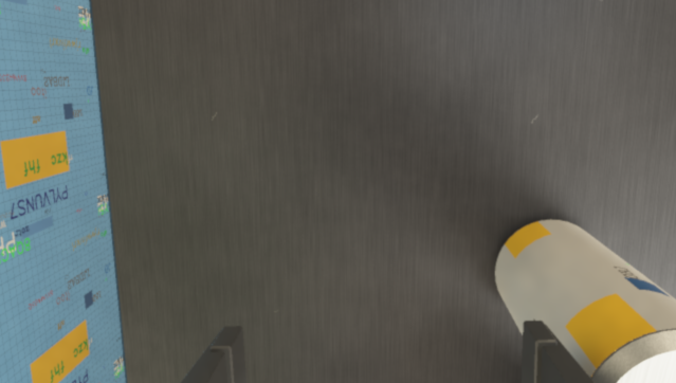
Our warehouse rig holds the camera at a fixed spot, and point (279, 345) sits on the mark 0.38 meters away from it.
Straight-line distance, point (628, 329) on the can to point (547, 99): 0.174 meters.
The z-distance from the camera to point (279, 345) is 0.38 meters.
